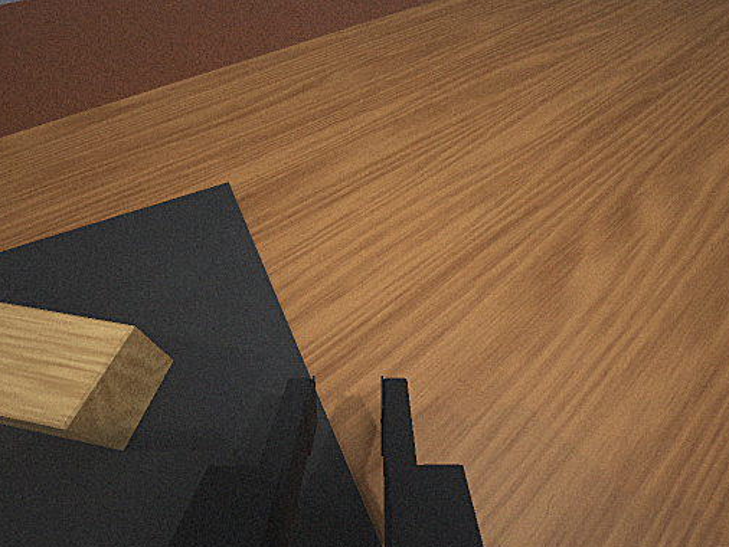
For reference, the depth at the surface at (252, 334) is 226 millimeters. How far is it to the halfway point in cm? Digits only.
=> 11.3
